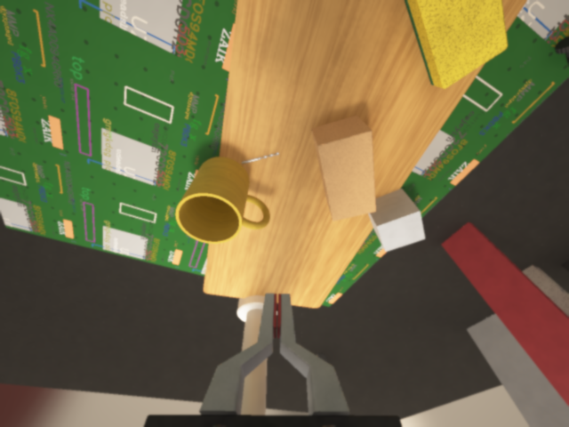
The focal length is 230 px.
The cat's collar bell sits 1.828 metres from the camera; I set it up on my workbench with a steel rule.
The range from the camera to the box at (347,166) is 0.261 metres.
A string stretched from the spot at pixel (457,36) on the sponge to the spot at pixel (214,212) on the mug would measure 0.328 metres.
